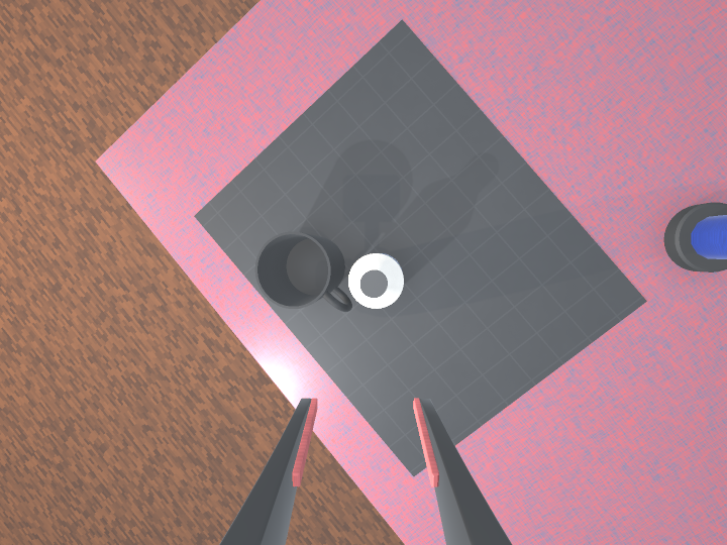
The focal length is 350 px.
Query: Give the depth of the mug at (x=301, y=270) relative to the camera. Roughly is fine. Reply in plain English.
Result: Roughly 20 inches.
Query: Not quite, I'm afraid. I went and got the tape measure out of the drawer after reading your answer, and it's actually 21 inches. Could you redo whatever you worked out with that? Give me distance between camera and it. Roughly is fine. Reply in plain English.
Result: The depth is 21 inches.
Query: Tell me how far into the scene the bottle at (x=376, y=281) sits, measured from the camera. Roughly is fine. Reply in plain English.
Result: 15 inches from the camera.
